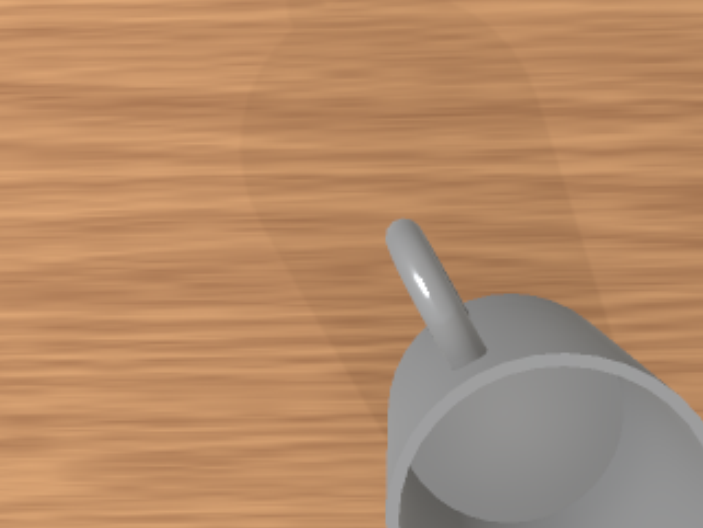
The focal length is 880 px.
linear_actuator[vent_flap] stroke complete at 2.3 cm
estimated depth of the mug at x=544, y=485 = 28.9 cm
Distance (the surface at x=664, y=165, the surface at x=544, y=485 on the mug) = 11 cm
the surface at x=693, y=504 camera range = 21.7 cm
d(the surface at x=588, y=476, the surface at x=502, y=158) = 10.8 cm
